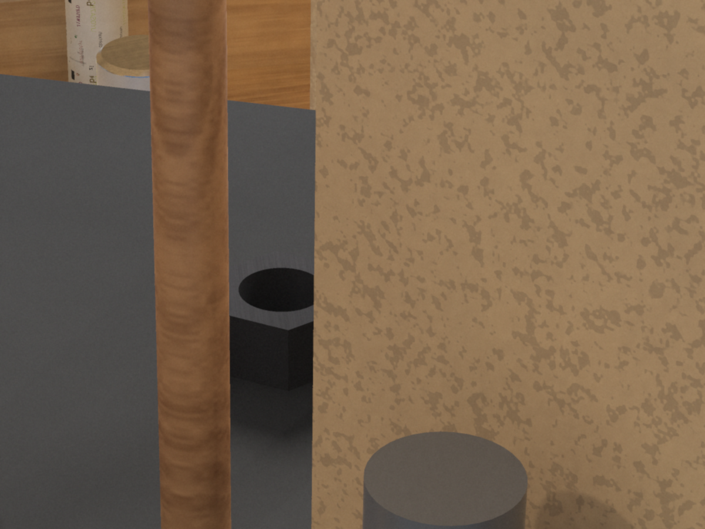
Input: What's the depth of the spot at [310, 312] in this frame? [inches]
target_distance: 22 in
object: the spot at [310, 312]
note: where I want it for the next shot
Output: Around 28.7 in.
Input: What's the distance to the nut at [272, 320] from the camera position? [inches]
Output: Maybe 28.5 in.
